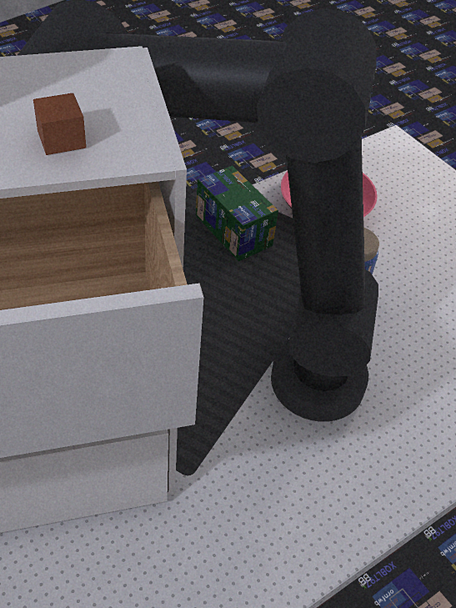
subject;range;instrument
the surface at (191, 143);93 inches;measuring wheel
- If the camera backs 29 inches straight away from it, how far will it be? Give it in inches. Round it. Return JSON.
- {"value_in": 122}
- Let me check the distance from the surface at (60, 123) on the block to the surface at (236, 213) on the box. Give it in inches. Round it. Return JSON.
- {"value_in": 20}
